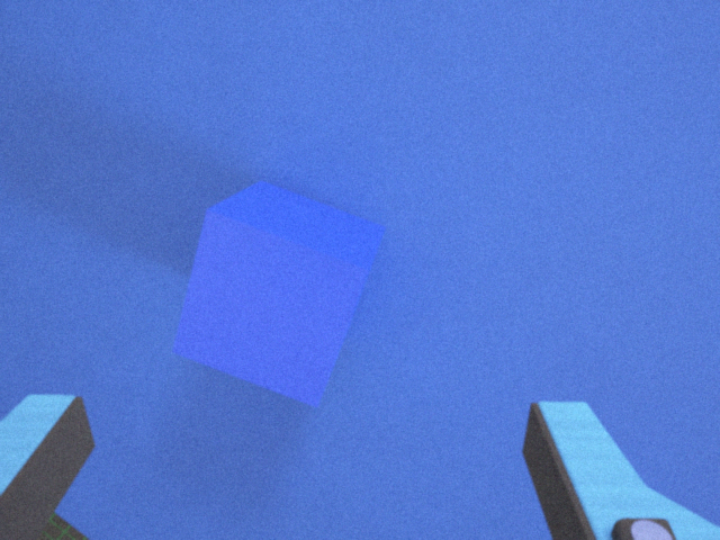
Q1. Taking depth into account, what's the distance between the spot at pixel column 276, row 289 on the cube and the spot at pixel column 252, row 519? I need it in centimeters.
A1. Approx. 13.6 centimetres.

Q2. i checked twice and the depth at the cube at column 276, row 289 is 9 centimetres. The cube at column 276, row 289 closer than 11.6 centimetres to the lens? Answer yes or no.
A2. Yes.

